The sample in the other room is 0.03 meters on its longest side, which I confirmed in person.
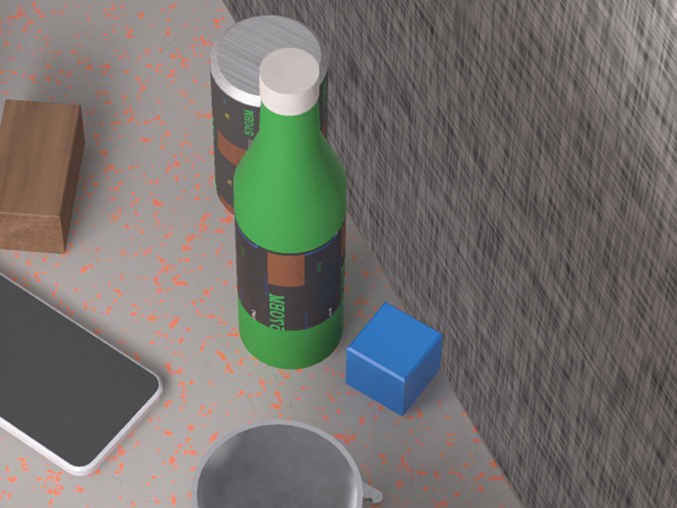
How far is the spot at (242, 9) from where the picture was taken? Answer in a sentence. Along the camera's viewing axis, the spot at (242, 9) is 2.61 meters out.
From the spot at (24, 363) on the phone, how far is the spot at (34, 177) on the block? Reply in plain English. Straight-line distance, the spot at (24, 363) on the phone to the spot at (34, 177) on the block: 0.11 meters.
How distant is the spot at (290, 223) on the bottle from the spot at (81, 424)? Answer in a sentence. The spot at (290, 223) on the bottle and the spot at (81, 424) are 0.18 meters apart.
